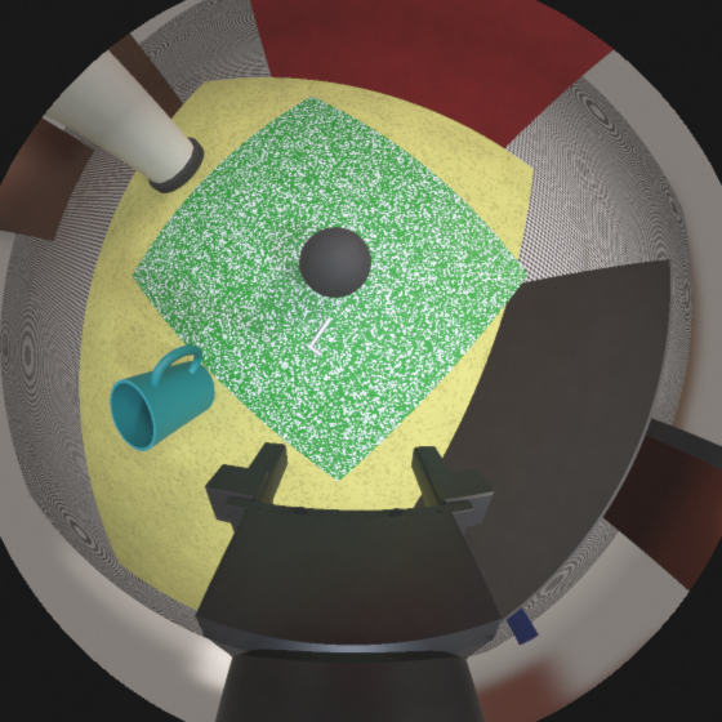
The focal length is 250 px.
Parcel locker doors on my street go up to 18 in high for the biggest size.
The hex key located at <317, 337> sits 10 in from the camera.
